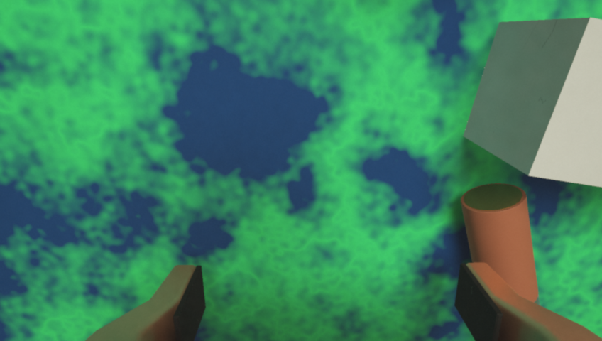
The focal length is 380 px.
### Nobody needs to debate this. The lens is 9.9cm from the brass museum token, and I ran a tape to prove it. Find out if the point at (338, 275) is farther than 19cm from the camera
nope

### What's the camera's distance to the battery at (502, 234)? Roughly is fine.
13cm

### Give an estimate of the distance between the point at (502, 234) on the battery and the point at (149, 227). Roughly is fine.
13cm

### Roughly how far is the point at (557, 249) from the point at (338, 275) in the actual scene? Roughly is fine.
9cm

